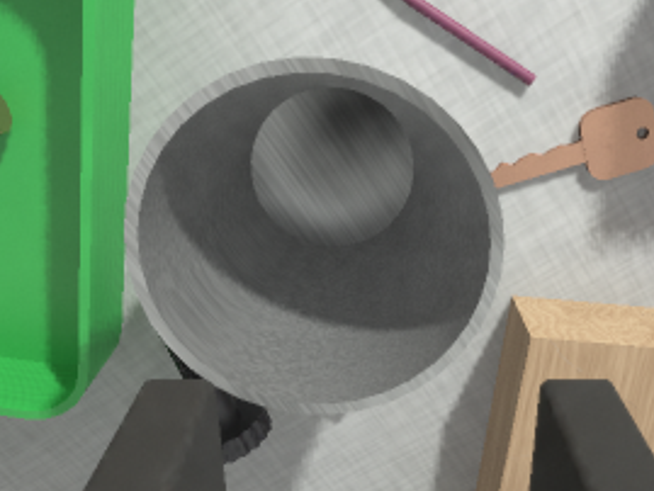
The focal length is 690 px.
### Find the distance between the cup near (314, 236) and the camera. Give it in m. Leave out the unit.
0.235

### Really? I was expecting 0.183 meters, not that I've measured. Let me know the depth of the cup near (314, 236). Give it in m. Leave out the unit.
0.235

